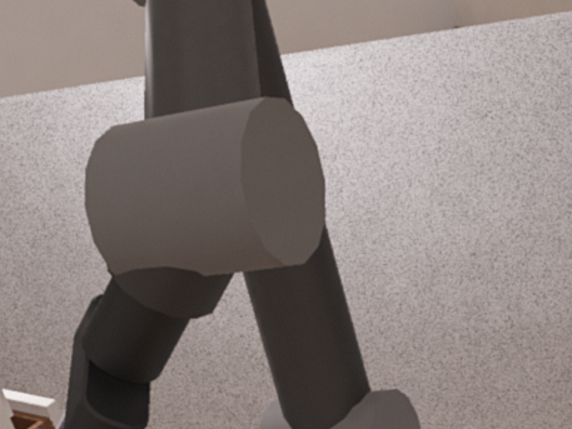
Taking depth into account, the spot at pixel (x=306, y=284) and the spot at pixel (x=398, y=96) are 0.47 metres apart.
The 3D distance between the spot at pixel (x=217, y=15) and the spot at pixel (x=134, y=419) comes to 0.3 metres.
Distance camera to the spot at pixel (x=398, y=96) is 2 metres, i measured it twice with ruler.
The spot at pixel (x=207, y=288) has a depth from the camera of 1.17 metres.
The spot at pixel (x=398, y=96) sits 2 metres from the camera.
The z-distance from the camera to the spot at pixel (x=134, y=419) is 1.18 metres.
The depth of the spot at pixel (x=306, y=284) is 1.58 metres.
